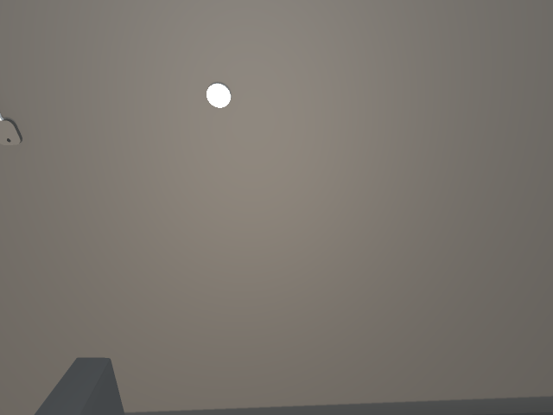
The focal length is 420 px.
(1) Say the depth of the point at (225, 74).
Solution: 0.353 meters
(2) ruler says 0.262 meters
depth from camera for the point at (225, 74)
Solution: 0.262 meters
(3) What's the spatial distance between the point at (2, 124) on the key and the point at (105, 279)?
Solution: 0.149 meters
